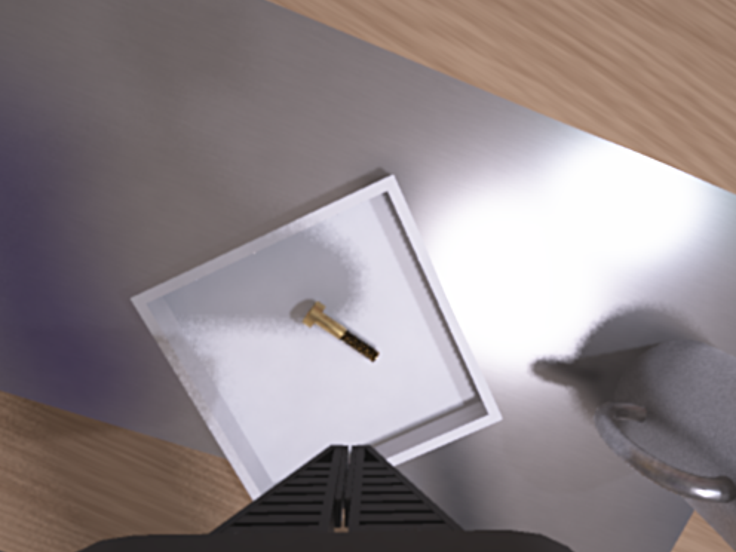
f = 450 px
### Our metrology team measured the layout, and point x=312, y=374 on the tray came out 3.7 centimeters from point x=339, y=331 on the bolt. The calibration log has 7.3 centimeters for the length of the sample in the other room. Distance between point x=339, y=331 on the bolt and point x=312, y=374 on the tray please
The answer is 3.7 centimeters.

